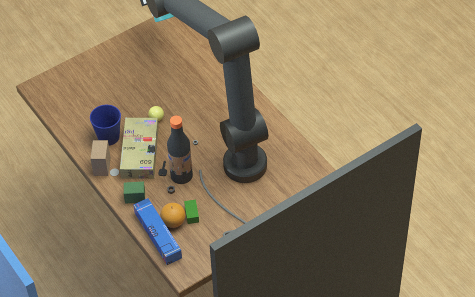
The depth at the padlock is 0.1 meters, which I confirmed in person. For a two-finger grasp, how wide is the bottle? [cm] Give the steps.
Distance from the camera ≈ 325.0 cm
Edge pixels: (168, 151), (190, 148)
Apparent span = √((190 − 168)² + (151 − 148)²) = 22 px
Focal length ≈ 1250 px
Real span = distance from the camera × apparent span / focal length = 325.0 × 22 / 1250 = 5.7 cm
